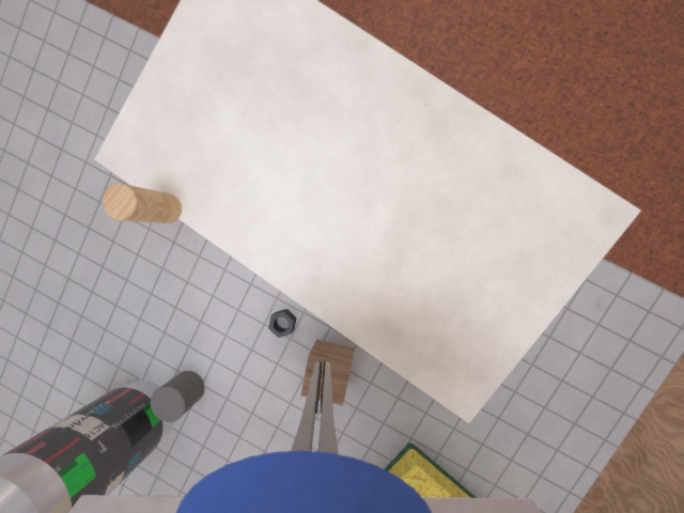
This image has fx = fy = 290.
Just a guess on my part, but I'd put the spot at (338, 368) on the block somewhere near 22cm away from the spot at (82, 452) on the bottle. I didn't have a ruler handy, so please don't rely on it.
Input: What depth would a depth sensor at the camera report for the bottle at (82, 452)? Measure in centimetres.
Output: 18.6cm
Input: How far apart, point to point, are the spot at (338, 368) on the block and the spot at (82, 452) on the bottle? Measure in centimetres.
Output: 17.1cm
